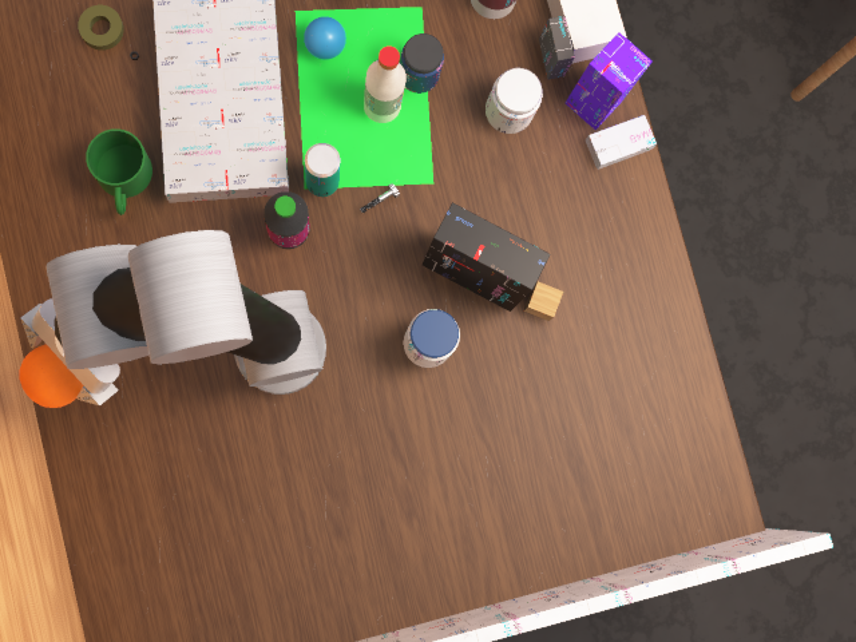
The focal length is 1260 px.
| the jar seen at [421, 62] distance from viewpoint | 1.94 m. |
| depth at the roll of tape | 1.99 m. |
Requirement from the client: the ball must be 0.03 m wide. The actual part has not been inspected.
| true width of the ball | 0.07 m. |
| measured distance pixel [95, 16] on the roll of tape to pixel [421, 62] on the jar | 0.53 m. |
